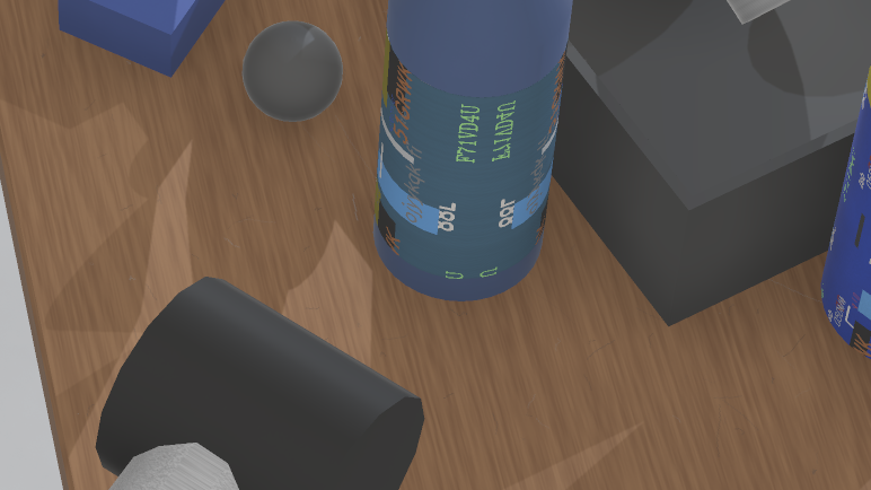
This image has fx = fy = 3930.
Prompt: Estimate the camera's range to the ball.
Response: Seen from the camera, the ball lies at a depth of 155 centimeters.

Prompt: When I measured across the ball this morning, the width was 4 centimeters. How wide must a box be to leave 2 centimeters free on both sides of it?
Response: Going by the figure you gave, it's 8 centimeters.

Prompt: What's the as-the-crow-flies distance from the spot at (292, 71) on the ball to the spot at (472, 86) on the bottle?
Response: The straight-line distance between the spot at (292, 71) on the ball and the spot at (472, 86) on the bottle is 15 centimeters.

